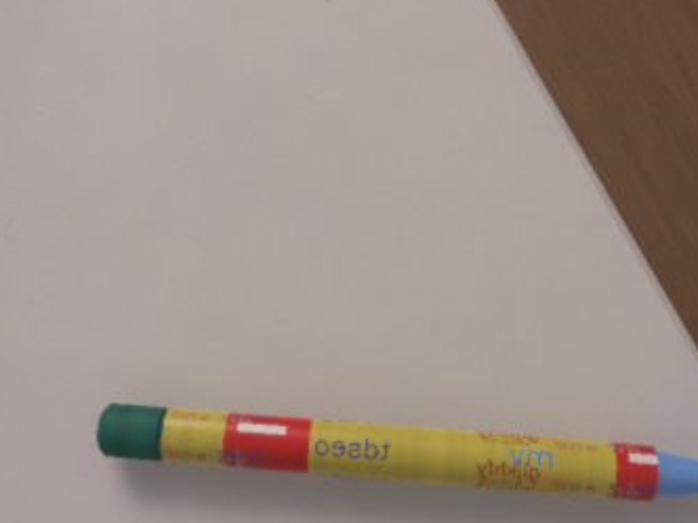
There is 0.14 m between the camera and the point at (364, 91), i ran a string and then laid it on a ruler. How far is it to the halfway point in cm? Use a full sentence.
That would be 7 centimeters.
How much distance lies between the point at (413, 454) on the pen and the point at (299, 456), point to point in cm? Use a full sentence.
The straight-line distance between the point at (413, 454) on the pen and the point at (299, 456) is 1.6 centimeters.
